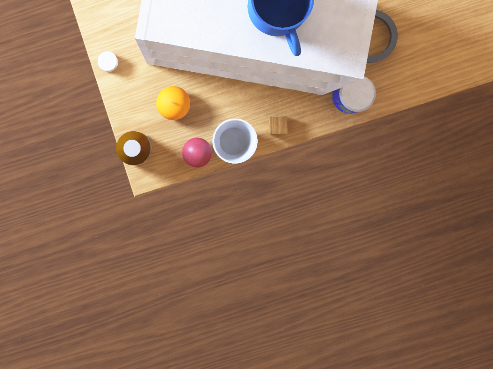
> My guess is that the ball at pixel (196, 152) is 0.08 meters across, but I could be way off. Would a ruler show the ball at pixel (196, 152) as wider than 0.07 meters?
nope
